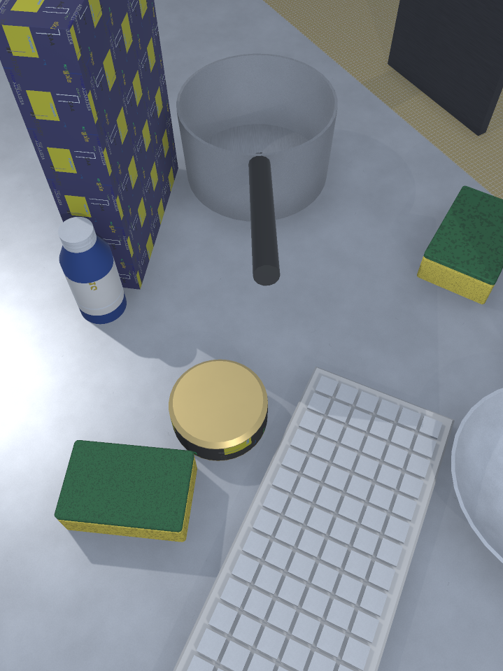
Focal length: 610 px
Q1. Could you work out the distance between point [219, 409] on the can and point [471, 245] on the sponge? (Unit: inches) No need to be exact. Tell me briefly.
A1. Looks like 12 inches.

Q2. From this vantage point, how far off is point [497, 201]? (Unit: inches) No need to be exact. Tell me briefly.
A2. 25 inches from the camera.

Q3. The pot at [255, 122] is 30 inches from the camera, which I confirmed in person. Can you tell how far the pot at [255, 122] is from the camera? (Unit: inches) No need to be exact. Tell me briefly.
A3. The depth is 30 inches.

